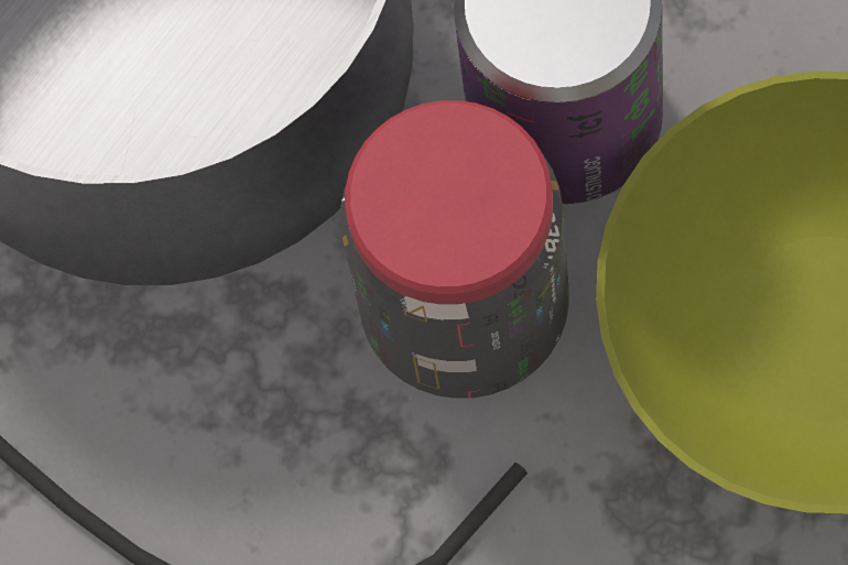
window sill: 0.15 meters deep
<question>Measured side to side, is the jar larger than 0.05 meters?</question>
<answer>yes</answer>
